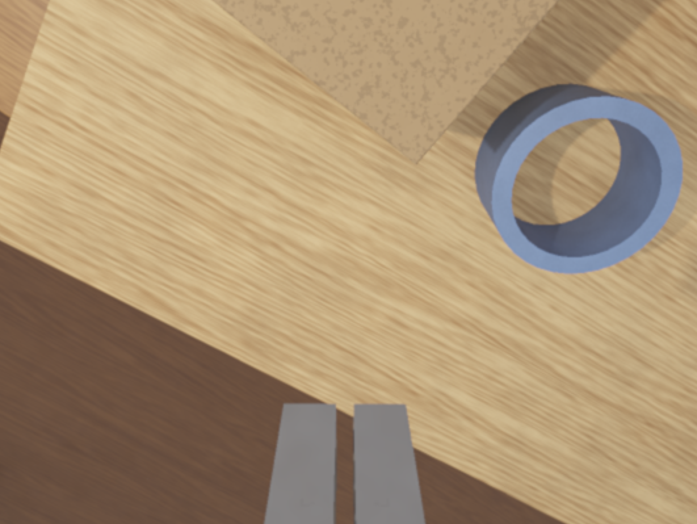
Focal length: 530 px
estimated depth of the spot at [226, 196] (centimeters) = 33.1
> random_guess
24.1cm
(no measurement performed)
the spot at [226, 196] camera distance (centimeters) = 33.1
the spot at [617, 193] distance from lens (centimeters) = 31.3
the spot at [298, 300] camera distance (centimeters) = 36.3
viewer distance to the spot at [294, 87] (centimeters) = 30.1
